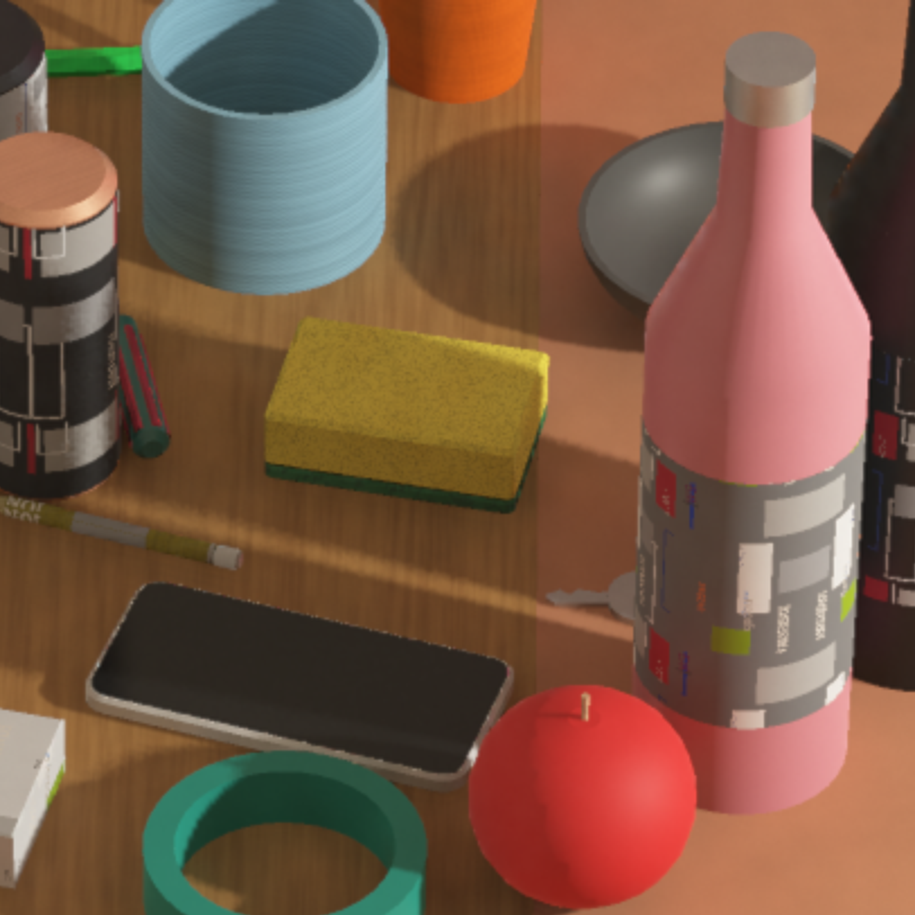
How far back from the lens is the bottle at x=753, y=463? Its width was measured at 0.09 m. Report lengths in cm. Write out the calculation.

True size = 9.0 cm (from the question)
Endpoints: (643, 418), (864, 427)
Size in the image = sqrt((864 - 643)**2 + (427 - 418)**2) = 221 px
Focal length ~ 9530 px
Depth = focal length * true size / size in the image = 9530 * 9.0 / 221 = 388.1 cm
